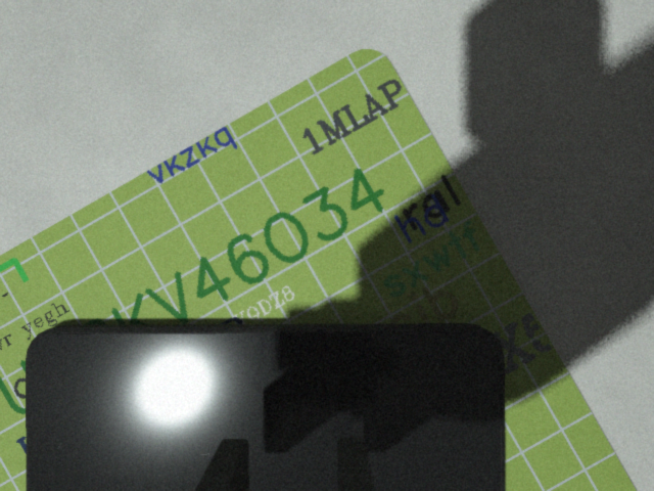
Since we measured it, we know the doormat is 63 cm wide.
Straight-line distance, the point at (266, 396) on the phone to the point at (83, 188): 9.4 cm.
